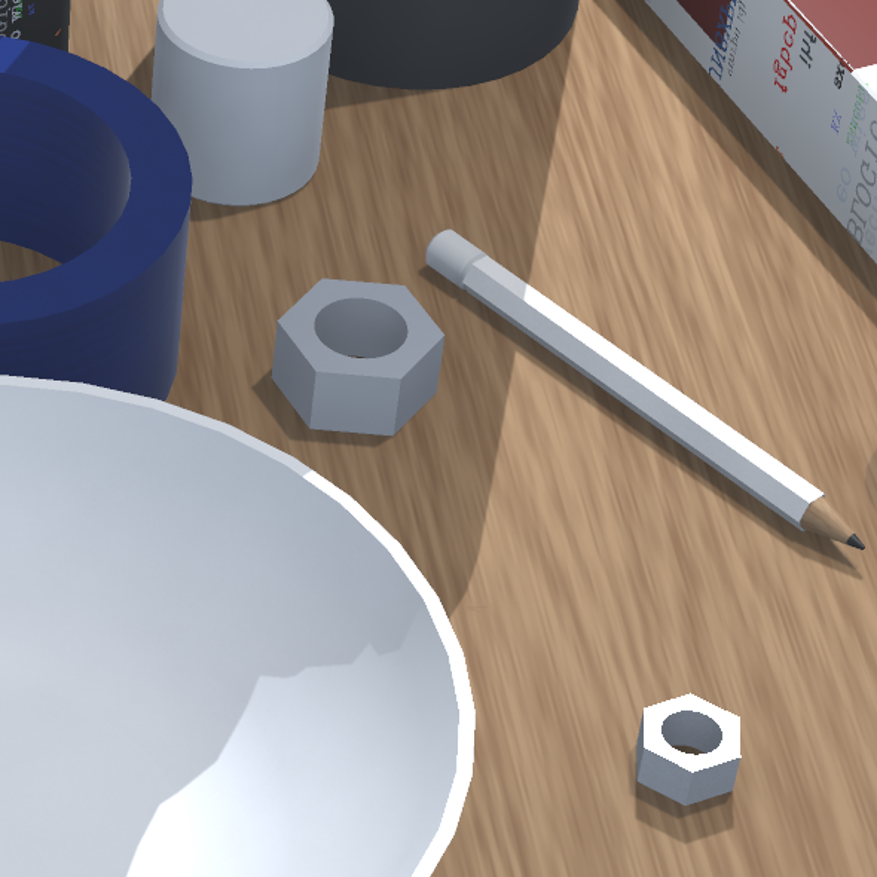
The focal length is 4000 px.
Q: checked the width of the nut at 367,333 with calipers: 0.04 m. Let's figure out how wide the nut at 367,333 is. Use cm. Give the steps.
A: True size ≈ 4.0 cm (from the question)
No estimate is needed, so the answer is 4.0 cm.
